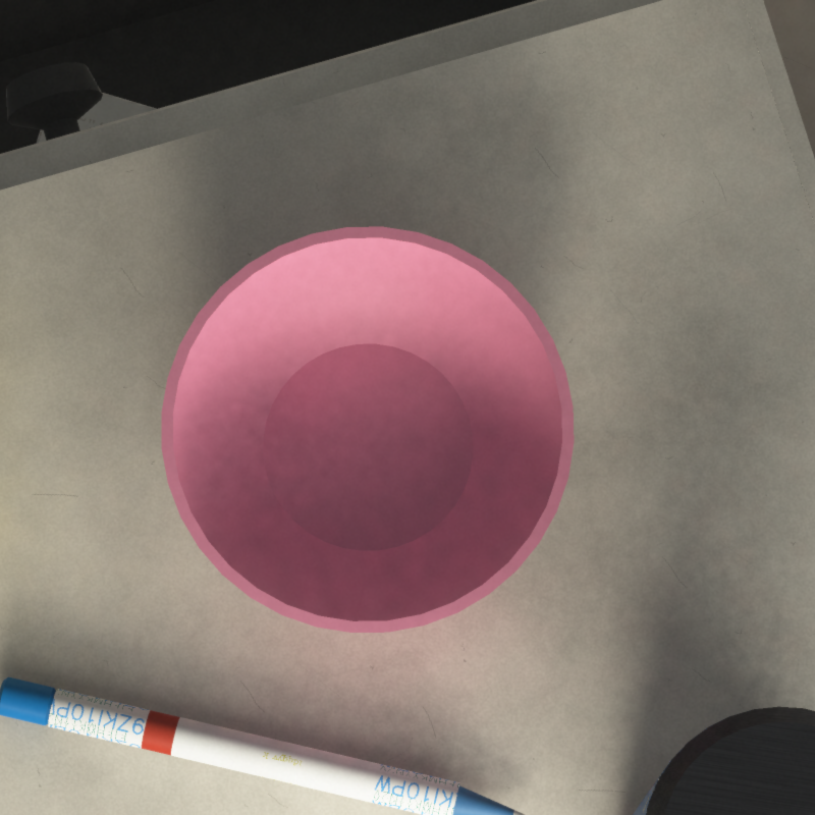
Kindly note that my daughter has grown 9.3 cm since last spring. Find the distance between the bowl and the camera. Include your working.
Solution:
Real span ≈ 10.6 cm
Edges: (161, 429), (573, 429)
Span in pixels = 573 − 161 = 412 px
Focal length ≈ 4000 px
Depth = focal length × real span / span in pixels = 4000 × 10.6 / 412 = 102.9 cm
